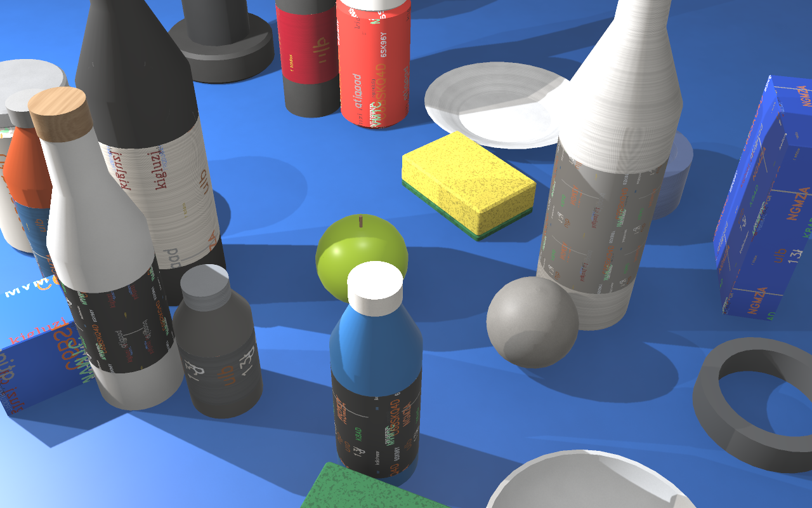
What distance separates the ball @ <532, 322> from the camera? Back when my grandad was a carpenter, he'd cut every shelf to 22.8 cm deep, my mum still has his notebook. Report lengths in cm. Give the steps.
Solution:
Actual size ≈ 6.5 cm
Edges: (486, 322), (578, 322)
Size in pixels = 578 − 486 = 92 px
Focal length ≈ 820 px
Depth = focal length × actual size ÷ size in pixels = 820 × 6.5 ÷ 92 = 57.9 cm
